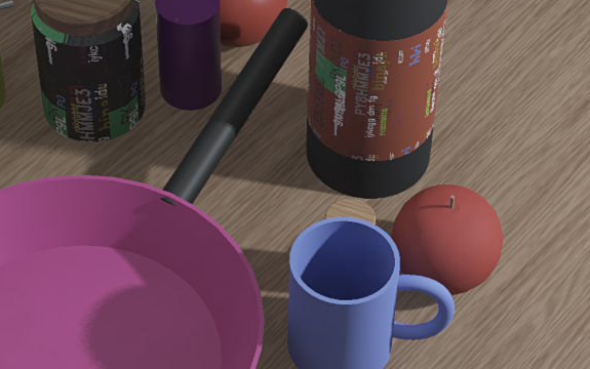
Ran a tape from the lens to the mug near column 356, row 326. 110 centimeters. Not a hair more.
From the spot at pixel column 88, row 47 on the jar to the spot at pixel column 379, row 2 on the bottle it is 20.9 centimeters.
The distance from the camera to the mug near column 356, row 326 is 110 centimeters.
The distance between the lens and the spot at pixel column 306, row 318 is 110.8 centimeters.
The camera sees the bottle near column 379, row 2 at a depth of 110.5 centimeters.
